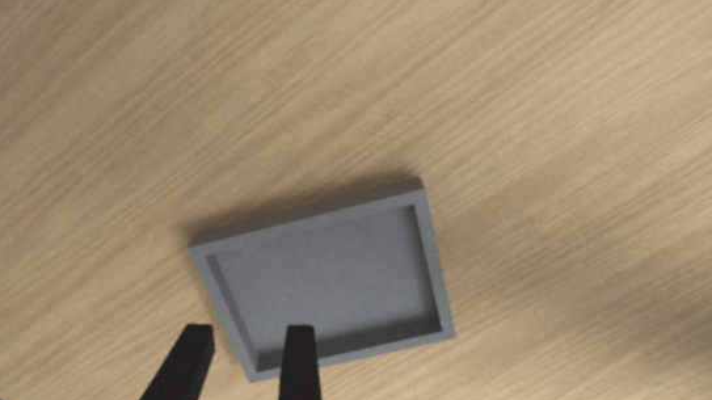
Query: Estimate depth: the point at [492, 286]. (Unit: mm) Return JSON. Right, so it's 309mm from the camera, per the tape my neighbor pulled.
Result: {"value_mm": 309}
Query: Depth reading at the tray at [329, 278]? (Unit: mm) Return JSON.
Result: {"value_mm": 297}
